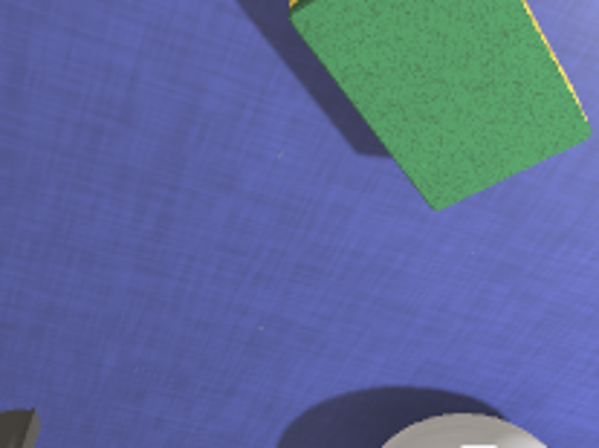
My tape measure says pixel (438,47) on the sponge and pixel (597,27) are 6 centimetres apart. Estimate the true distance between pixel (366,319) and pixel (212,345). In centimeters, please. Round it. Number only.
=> 7
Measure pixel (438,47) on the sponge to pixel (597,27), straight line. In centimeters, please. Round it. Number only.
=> 6
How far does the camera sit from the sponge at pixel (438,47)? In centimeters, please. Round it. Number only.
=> 23
